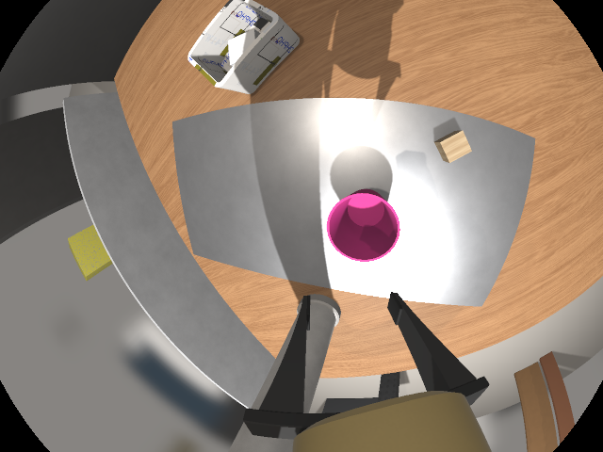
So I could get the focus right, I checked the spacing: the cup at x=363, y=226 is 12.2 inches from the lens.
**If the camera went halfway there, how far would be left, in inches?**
That would be 6.1 inches.

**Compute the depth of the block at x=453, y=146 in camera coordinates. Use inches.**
7.9 inches.

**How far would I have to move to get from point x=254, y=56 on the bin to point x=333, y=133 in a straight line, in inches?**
6 inches

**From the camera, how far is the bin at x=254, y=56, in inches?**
Depth: 8 inches.

